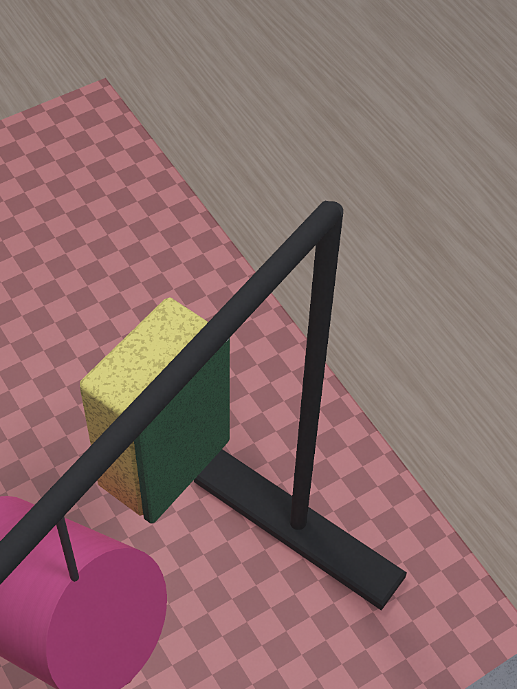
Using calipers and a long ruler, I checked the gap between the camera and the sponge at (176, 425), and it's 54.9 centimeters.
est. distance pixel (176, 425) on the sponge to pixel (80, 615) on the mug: 9.6 centimeters
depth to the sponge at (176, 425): 54.9 centimeters
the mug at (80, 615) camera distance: 55 centimeters
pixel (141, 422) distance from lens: 50.2 centimeters
